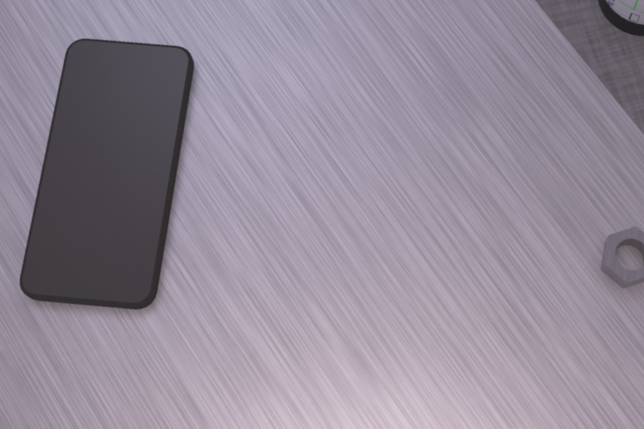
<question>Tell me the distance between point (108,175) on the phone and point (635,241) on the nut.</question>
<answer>approximately 0.271 metres</answer>
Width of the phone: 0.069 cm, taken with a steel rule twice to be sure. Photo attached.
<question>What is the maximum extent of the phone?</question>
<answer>approximately 0.142 metres</answer>
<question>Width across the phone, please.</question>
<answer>That 0.069 cm doesn't fit this picture. I'd estimate 0.069 metres.</answer>
